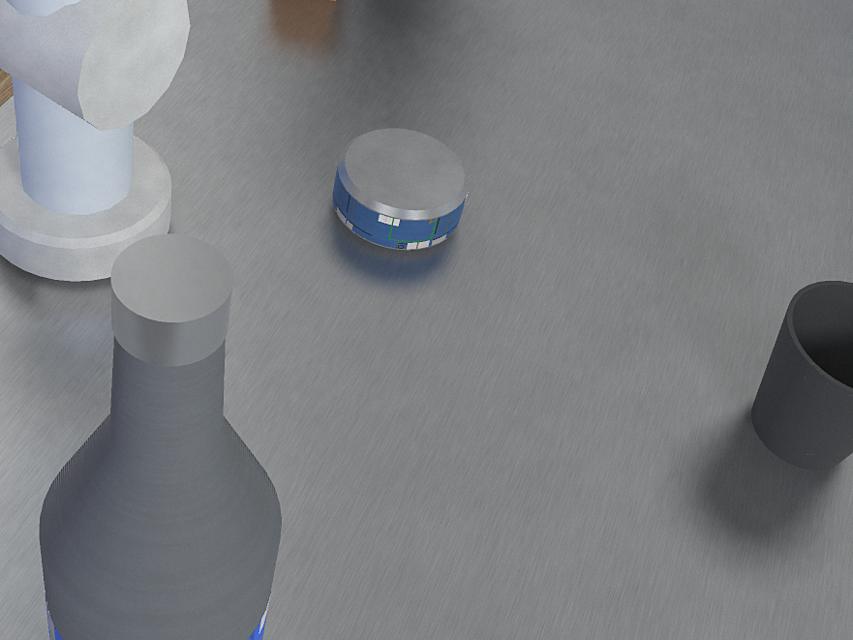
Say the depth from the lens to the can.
~726 mm

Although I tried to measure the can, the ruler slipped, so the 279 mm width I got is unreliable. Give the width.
~82 mm

